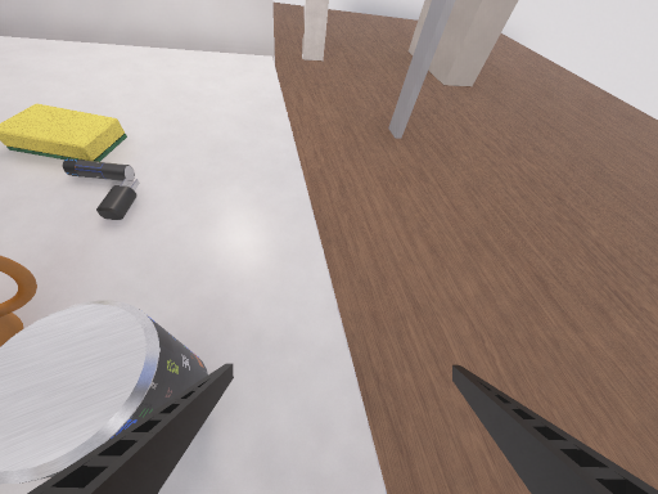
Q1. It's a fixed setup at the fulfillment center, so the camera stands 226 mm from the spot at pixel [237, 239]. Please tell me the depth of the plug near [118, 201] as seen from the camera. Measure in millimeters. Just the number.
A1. 216

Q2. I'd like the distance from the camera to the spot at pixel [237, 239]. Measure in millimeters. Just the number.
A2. 226

